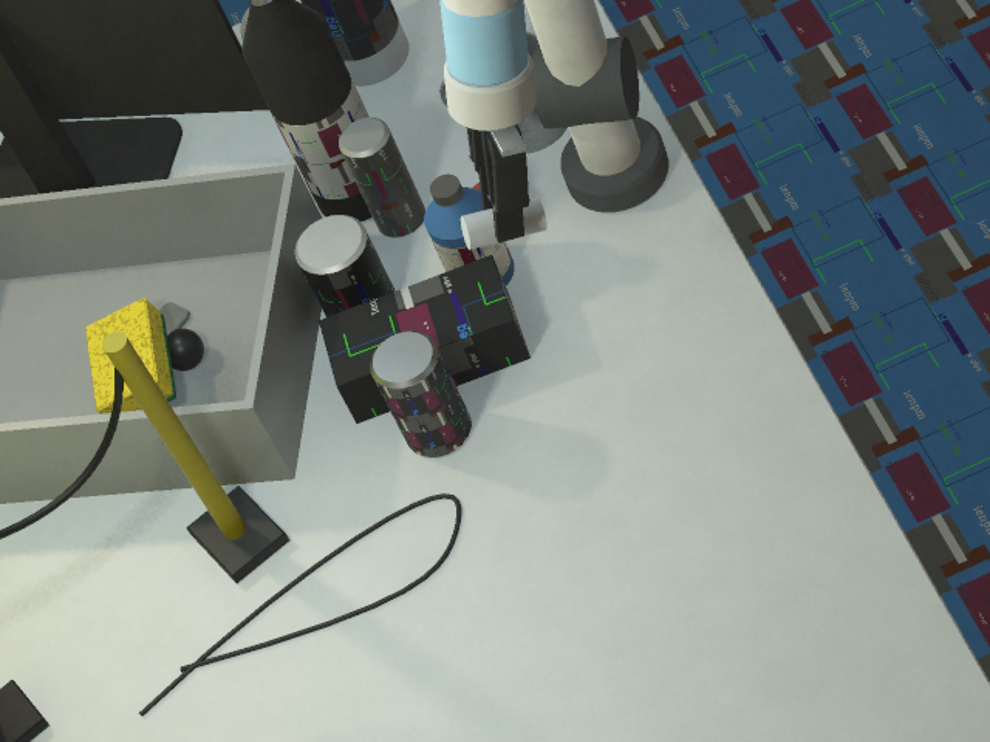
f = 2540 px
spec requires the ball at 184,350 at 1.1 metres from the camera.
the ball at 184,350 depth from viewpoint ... 2.54 metres
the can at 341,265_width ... 0.07 metres
